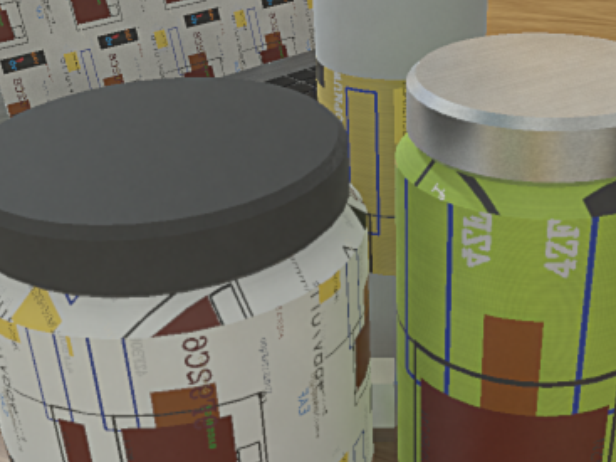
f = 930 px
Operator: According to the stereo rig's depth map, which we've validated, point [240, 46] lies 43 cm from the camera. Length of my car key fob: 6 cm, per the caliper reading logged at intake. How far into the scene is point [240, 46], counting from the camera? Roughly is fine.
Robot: 43 cm.
